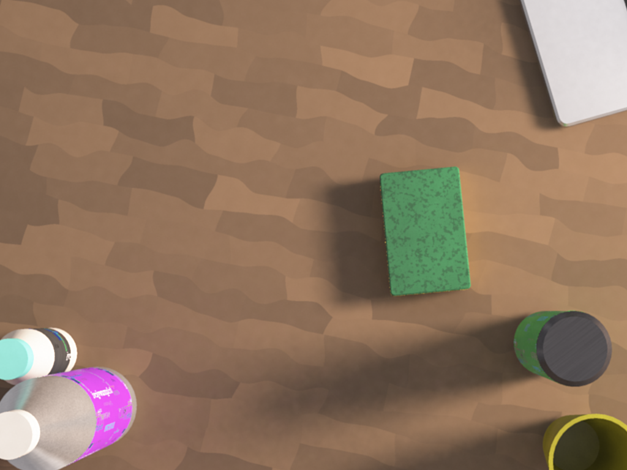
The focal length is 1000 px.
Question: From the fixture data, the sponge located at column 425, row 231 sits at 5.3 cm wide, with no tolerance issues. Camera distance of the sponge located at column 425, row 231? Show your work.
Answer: Actual size = 5.3 cm (given)
Opposite edges: (385, 235), (464, 227)
Size in the image = √((464 − 385)² + (235 − 227)²) = 79 px
Distance from the camera = focal length × actual size ÷ size in the image = 1000 × 5.3 ÷ 79 = 67.1 cm
